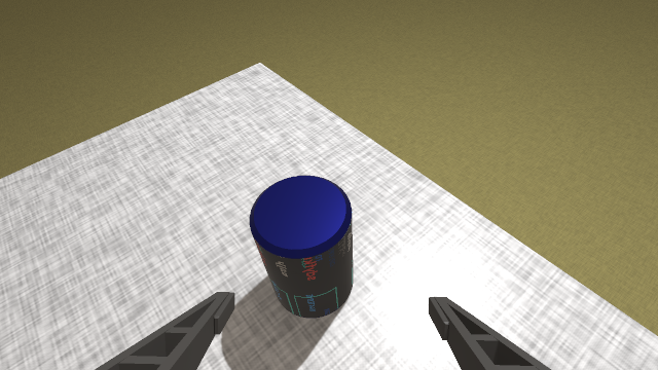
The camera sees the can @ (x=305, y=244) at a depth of 23.8 cm.
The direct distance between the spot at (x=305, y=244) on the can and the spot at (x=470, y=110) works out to 158.7 cm.
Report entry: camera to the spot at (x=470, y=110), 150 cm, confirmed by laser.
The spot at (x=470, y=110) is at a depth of 150 cm.
